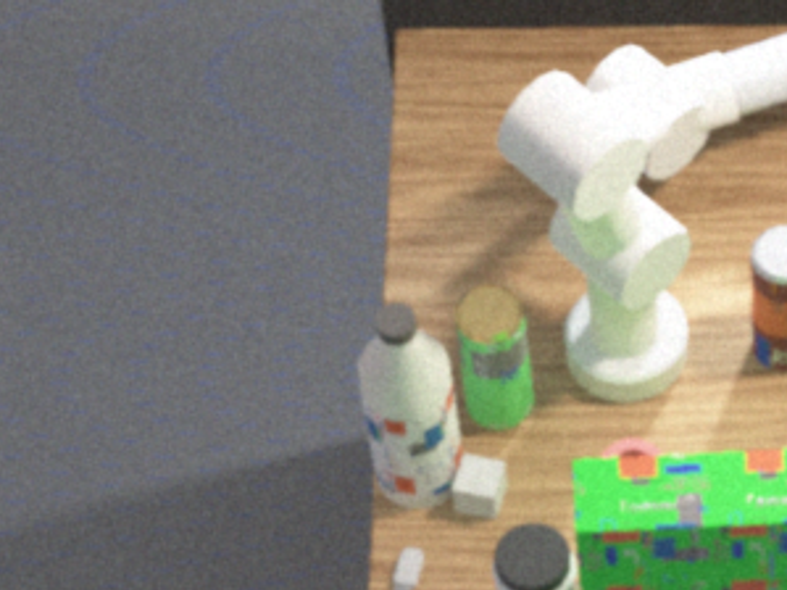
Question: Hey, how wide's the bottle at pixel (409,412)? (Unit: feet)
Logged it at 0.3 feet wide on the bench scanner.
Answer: 0.3 feet wide.

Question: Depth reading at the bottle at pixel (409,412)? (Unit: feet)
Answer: The depth is 12.2 feet.

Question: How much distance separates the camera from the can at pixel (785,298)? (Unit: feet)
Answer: The depth is 12.5 feet.

